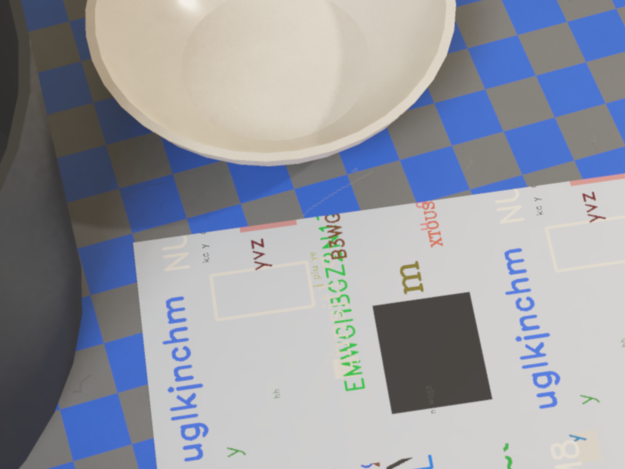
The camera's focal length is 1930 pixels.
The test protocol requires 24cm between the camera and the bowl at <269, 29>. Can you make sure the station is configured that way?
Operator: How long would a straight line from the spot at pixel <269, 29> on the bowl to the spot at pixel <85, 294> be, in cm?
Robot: ~11.2 centimetres.
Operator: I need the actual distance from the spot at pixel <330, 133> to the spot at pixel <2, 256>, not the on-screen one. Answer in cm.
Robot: ~15.2 centimetres.
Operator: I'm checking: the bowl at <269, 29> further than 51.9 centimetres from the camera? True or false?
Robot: True.
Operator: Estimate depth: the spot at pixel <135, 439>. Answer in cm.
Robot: ~56.9 centimetres.
